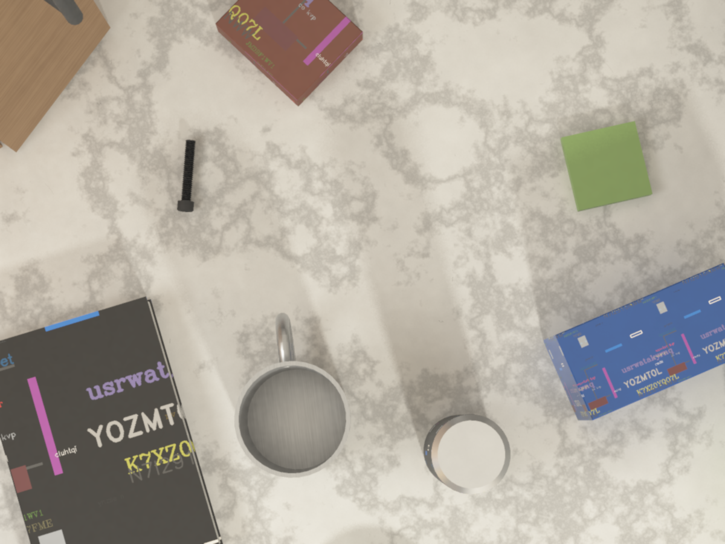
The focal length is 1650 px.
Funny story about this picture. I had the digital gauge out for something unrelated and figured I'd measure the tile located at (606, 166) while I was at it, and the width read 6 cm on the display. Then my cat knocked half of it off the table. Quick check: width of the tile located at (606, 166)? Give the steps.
Real size ≈ 6.0 cm, as given
No estimate is needed, so the answer is 6.0 cm.
